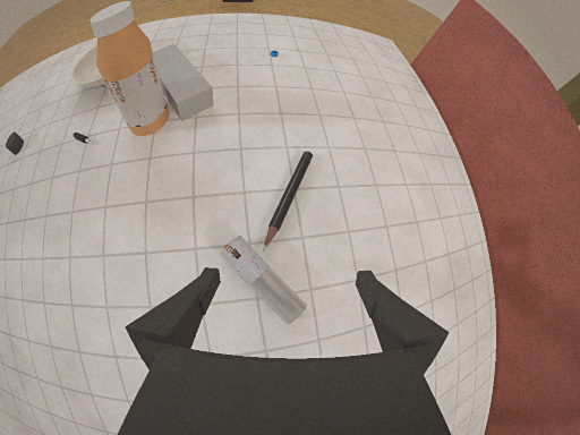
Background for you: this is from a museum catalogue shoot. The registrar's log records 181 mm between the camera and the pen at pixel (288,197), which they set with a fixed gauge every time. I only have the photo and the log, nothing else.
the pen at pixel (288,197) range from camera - 181 mm
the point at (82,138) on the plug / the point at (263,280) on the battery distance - 233 mm
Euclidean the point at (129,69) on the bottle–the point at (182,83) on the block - 71 mm
